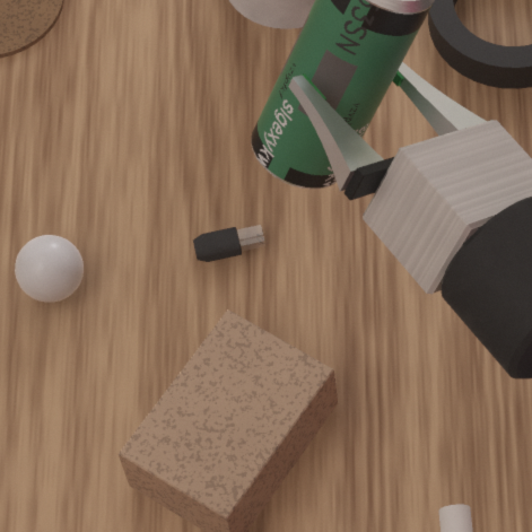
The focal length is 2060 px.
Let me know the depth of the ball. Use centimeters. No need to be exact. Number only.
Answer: 120
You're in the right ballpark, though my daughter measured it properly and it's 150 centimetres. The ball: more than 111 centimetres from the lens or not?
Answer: Yes.
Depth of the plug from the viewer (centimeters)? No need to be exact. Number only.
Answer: 155
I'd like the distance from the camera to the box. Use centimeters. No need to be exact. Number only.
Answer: 143
